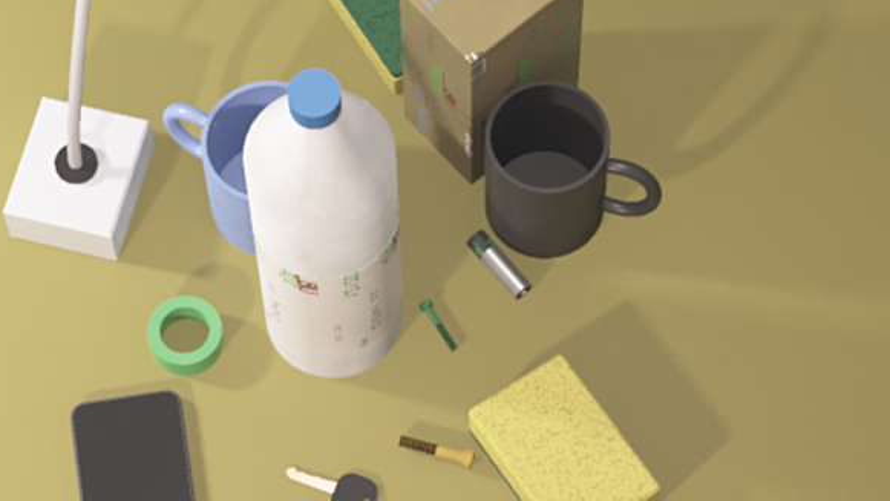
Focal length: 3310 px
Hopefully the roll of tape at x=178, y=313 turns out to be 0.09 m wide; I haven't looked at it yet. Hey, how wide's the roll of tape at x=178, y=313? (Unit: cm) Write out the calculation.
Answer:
Depth ≈ 209.2 cm
Edge pixels: (151, 343), (221, 328)
Apparent span = sqrt((221 - 151)^2 + (343 - 328)^2) = 72 px
True span = depth * apparent span / focal length = 209.2 * 72 / 3310 = 4.6 cm
